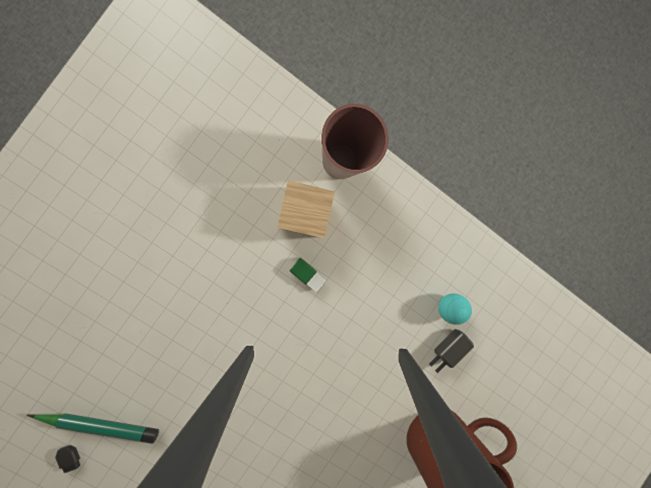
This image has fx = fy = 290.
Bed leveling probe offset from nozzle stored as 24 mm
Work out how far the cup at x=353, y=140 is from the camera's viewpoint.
340 mm
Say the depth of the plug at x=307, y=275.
352 mm
